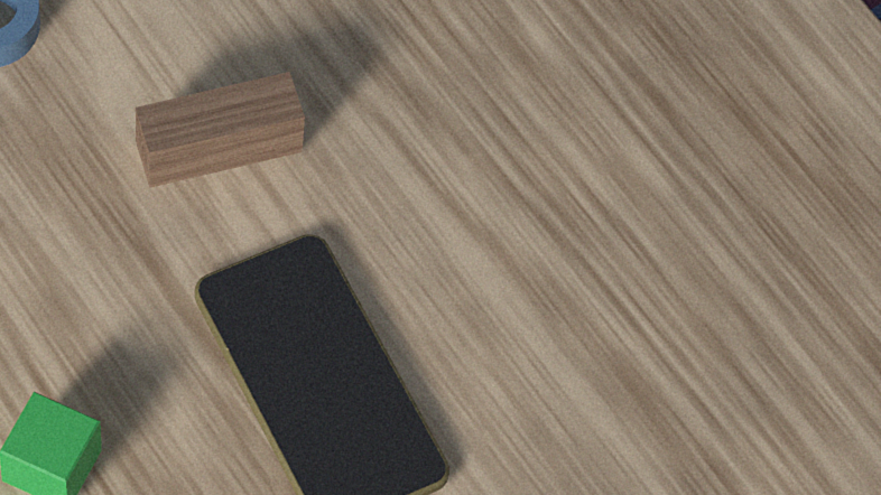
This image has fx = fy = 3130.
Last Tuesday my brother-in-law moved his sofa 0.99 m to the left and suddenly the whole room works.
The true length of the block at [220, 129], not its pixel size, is 0.09 m.
